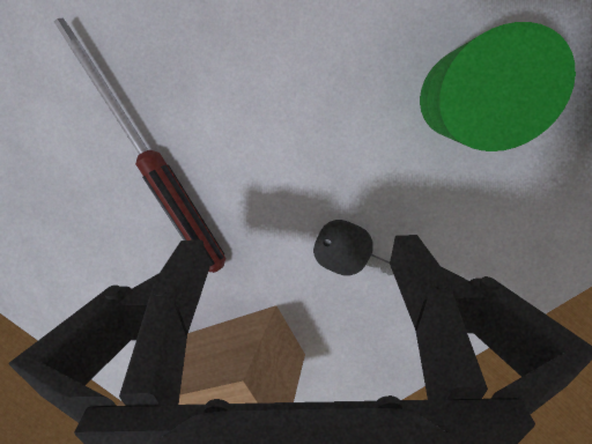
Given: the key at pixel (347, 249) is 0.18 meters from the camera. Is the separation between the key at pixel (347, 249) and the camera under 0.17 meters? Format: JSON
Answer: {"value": false}
